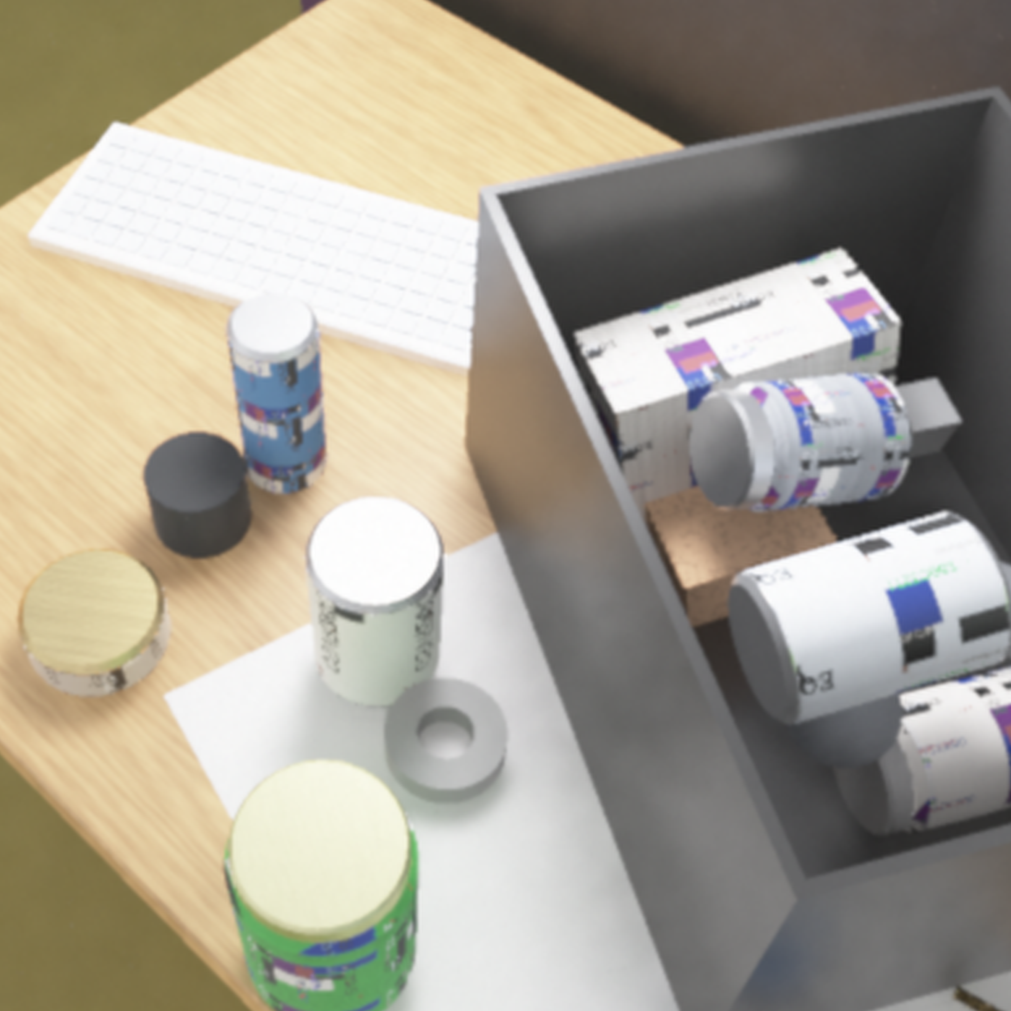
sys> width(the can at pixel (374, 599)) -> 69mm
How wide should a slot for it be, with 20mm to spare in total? That would be 89mm.
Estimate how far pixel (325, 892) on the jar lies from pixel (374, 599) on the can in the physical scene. It comes to 171mm.
